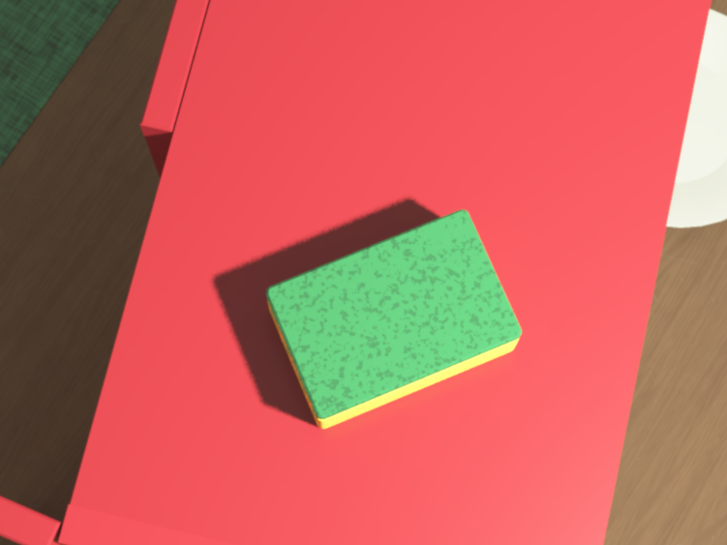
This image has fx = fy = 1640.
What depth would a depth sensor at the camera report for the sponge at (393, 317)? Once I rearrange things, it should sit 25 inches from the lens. Around 25.4 inches.
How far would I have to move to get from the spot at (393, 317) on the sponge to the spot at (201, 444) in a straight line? ~3.7 inches
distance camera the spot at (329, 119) Somewhere near 27.4 inches.
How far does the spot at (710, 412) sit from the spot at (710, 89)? Roughly 10.8 inches.
